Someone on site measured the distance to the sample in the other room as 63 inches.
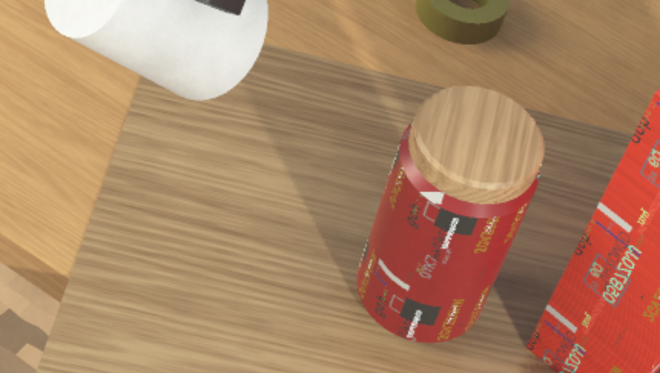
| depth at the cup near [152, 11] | 26 inches |
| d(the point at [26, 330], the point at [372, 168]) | 37 inches |
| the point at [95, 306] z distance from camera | 29 inches |
